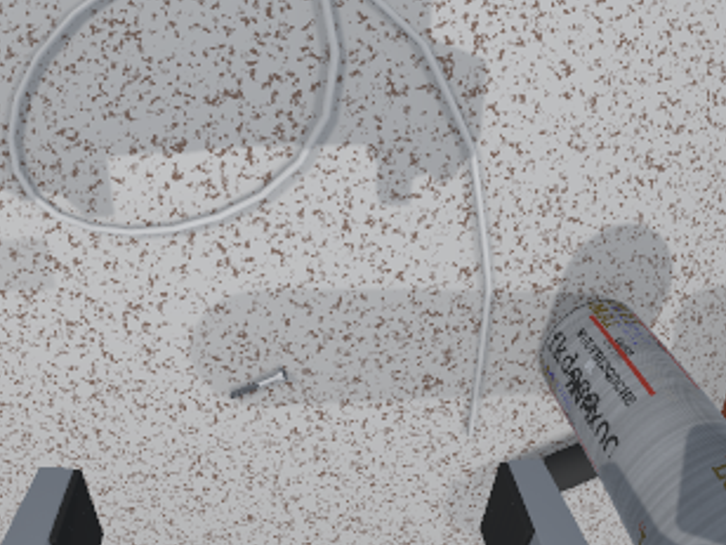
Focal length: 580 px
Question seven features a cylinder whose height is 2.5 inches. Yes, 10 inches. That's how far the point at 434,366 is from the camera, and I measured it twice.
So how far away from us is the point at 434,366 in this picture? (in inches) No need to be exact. 10 inches
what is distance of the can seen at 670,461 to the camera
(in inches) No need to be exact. ~6 inches
